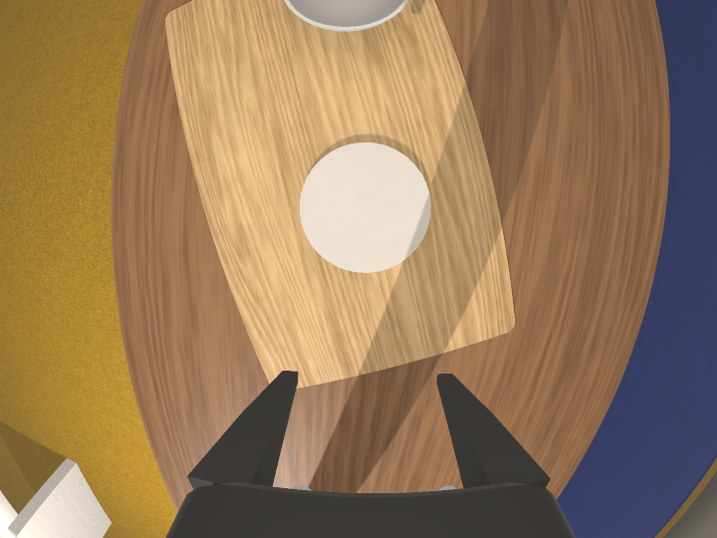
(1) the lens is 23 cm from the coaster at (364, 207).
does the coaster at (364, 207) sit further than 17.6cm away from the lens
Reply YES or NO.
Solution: YES
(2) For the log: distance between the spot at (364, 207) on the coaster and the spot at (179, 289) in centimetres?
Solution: ~16.8cm
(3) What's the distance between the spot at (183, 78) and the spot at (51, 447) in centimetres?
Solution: ~239cm
